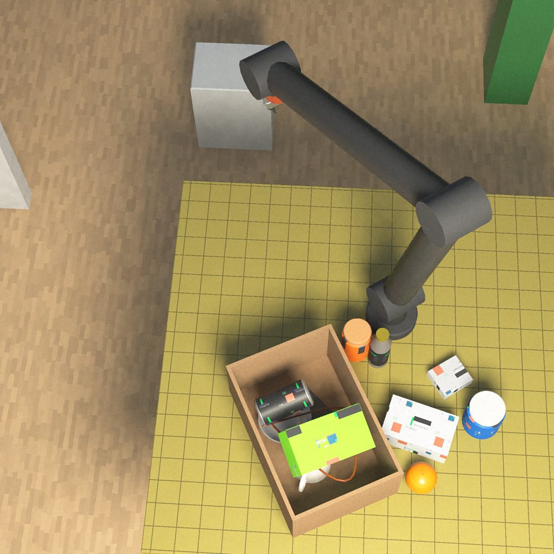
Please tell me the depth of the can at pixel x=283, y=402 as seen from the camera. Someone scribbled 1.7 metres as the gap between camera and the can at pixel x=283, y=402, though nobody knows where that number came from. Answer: The camera is 2.4 metres from the can at pixel x=283, y=402.
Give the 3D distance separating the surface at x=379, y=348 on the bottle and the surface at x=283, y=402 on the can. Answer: Roughly 0.3 metres in a straight line.
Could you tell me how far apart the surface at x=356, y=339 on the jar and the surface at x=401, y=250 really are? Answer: 0.3 metres
